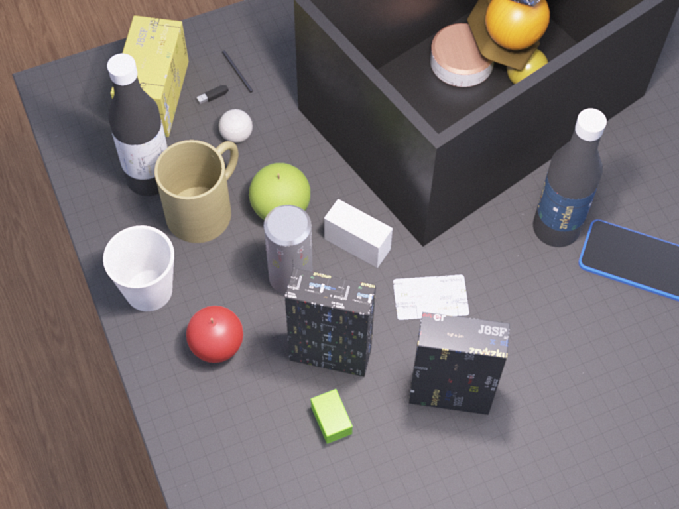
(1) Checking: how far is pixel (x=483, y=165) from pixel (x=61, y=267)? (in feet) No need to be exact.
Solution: About 4 ft apart.
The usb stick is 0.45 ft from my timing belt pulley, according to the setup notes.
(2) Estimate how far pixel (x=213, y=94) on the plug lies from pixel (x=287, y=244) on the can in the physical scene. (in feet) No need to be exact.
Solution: Straight line: 1 ft.
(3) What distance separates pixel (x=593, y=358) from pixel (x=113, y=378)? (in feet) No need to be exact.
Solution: It comes to 3 ft.
